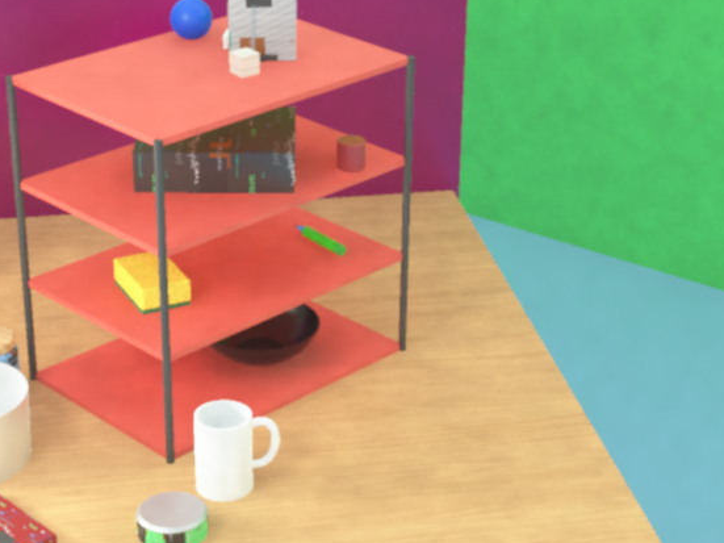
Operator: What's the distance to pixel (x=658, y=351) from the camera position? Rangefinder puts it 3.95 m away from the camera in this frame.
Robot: 3.95 m
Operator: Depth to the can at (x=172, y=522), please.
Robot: roughly 2.04 m
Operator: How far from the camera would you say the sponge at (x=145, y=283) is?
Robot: roughly 2.25 m
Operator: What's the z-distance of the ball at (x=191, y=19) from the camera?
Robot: roughly 2.31 m
